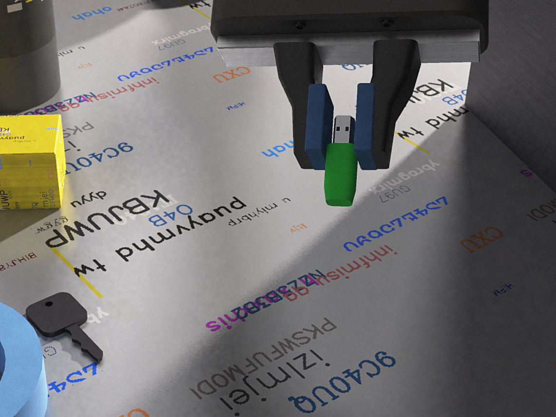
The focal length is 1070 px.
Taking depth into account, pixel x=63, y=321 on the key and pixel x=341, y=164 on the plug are 8 inches apart.
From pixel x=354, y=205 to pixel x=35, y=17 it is 9 inches.
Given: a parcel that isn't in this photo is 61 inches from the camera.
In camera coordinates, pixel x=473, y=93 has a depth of 28 inches.
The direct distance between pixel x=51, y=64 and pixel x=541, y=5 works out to 12 inches.
